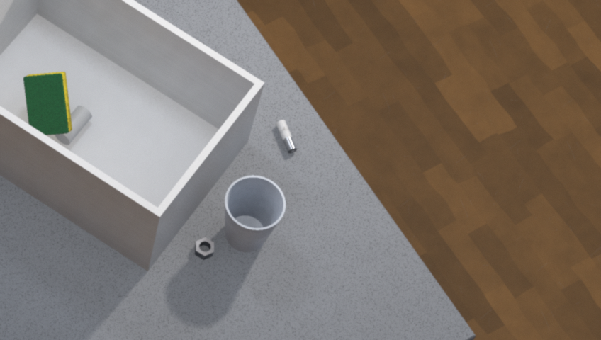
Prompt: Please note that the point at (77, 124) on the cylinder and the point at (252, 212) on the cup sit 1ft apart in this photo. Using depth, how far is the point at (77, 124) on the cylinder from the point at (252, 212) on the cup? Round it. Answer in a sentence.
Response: Measured in 3D, the distance from the point at (77, 124) on the cylinder to the point at (252, 212) on the cup is 1ft.

